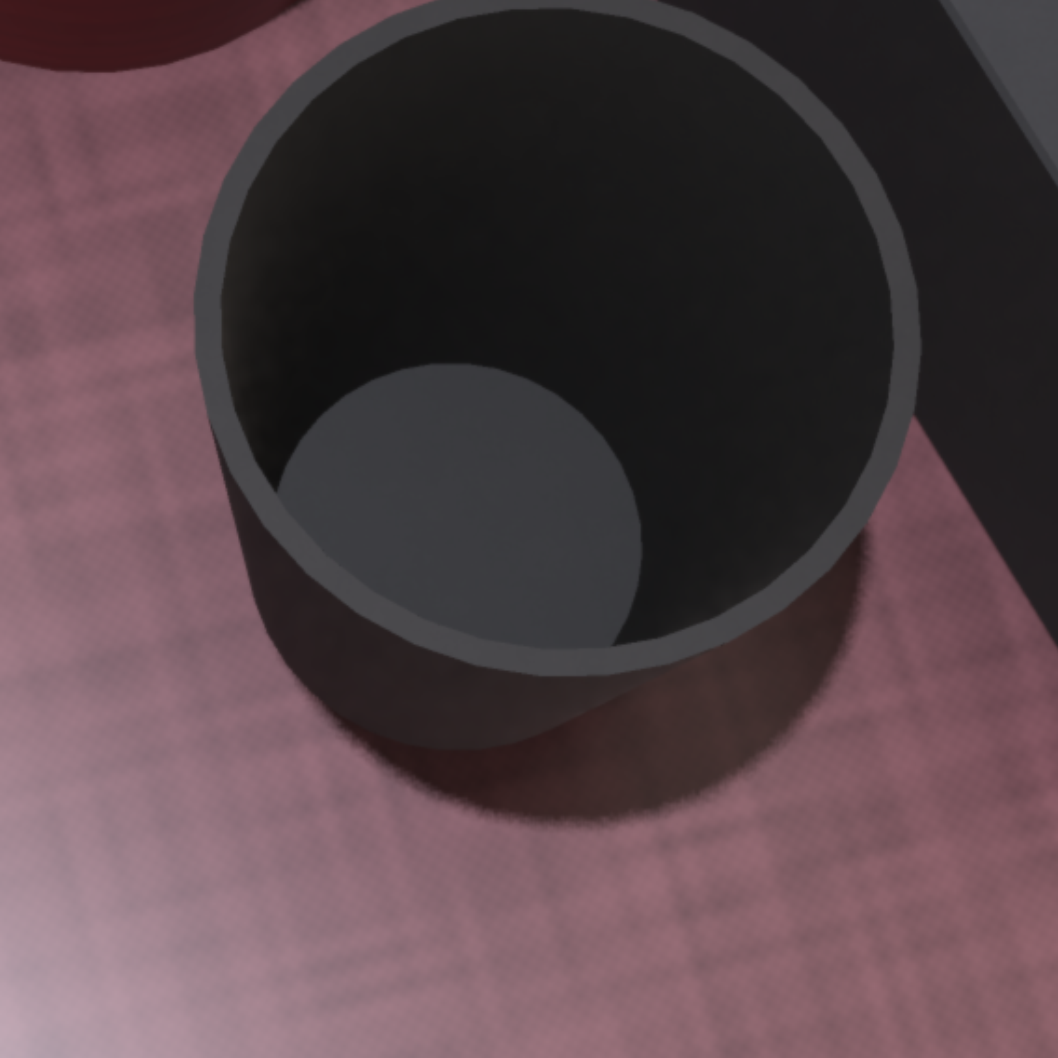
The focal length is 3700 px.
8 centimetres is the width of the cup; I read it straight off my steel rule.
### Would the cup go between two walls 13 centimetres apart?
yep

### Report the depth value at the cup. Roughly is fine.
That's 49 centimetres.

